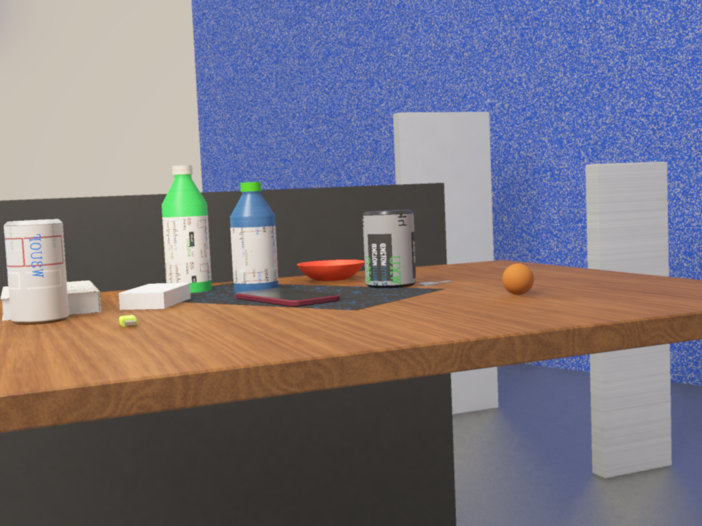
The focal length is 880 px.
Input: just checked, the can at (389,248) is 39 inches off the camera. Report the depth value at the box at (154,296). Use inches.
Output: 35.3
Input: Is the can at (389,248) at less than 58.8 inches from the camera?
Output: yes
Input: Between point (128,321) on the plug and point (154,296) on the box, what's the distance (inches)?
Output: 4.8
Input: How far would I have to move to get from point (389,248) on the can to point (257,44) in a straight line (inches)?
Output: 156.8
